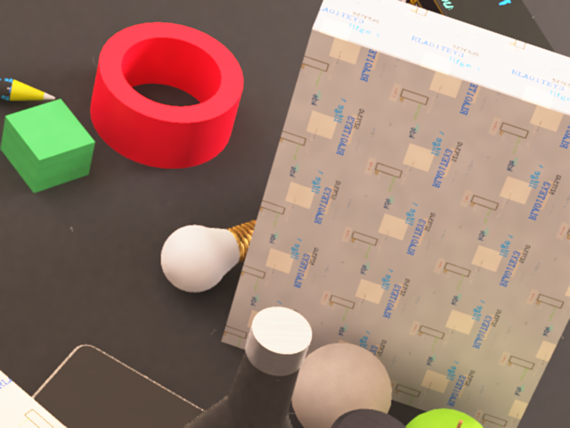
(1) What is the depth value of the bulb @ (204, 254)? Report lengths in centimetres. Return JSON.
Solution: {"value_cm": 133.2}
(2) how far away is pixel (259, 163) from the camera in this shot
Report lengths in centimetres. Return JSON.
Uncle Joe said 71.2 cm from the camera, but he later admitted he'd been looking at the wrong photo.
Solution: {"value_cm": 146.7}
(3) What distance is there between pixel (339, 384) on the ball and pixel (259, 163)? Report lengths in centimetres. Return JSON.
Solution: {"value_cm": 26.7}
